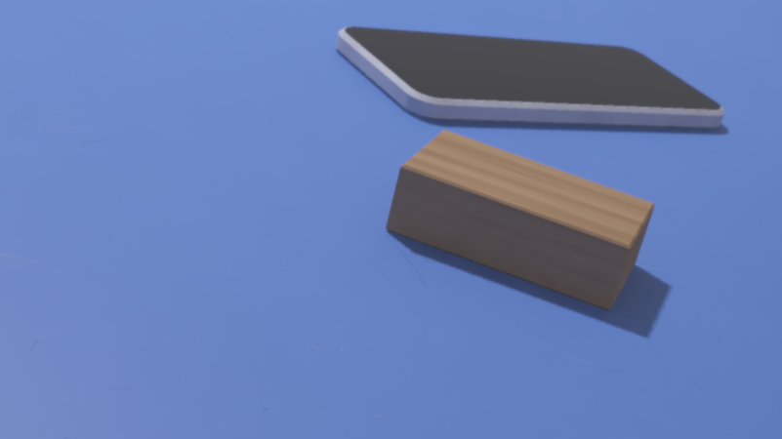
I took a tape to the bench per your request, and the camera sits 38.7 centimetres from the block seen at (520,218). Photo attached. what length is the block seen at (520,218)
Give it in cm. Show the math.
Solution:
Distance ≈ 38.7 cm (given)
Edges: (399, 175), (635, 258)
Size in the image = √((635 - 399)² + (258 - 175)²) = 250 px
Focal length ≈ 1410 px
Physical size = distance × size in the image / focal length = 38.7 × 250 / 1410 = 6.9 cm
